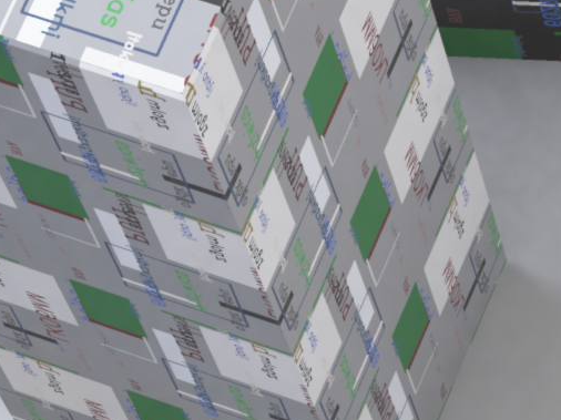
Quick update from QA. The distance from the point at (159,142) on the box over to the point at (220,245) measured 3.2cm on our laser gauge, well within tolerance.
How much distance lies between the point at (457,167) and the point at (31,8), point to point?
13.5cm
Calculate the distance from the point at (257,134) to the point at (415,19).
5.9cm
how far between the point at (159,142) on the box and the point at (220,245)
3.2cm
